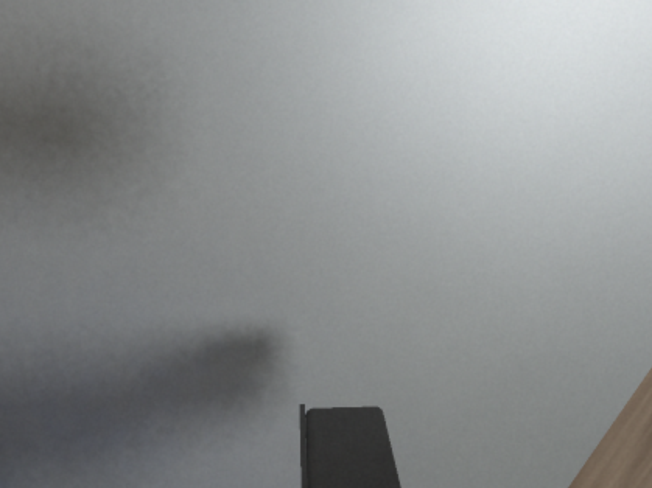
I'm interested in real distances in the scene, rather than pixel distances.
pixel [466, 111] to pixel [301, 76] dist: 3.6 cm
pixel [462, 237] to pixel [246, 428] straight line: 7.6 cm
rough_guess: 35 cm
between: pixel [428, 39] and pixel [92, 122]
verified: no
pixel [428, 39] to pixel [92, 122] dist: 7.3 cm
